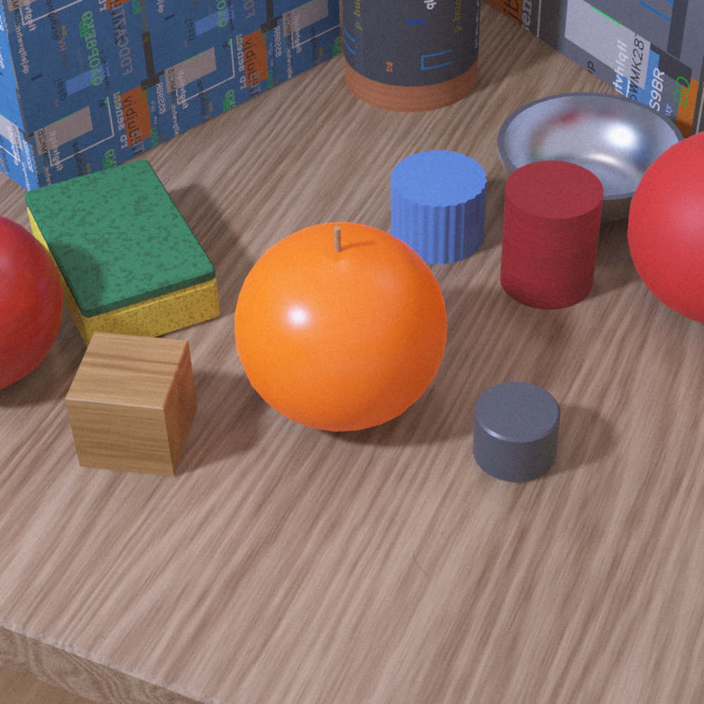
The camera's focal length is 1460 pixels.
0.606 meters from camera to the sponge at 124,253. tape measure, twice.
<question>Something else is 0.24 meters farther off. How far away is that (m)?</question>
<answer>0.846 meters</answer>
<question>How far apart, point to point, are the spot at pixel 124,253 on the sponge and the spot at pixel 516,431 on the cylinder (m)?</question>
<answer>Approximately 0.185 meters</answer>
